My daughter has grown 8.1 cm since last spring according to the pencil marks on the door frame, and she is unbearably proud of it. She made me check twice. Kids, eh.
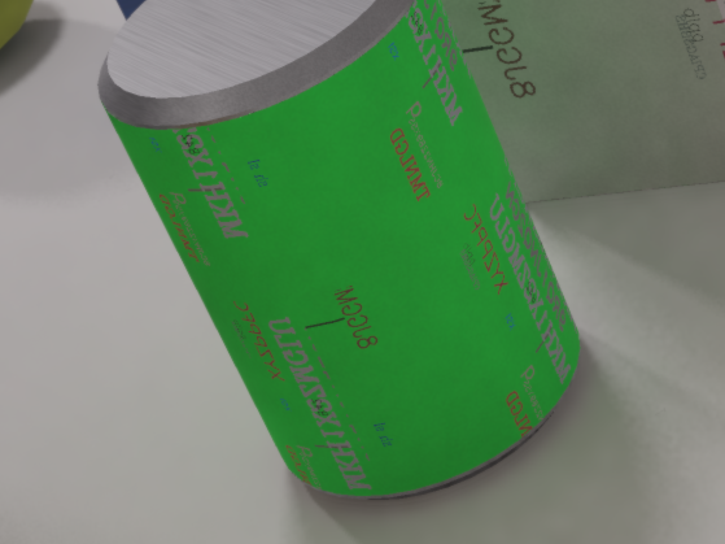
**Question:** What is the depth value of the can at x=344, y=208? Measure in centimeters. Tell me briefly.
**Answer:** The depth is 52.8cm.

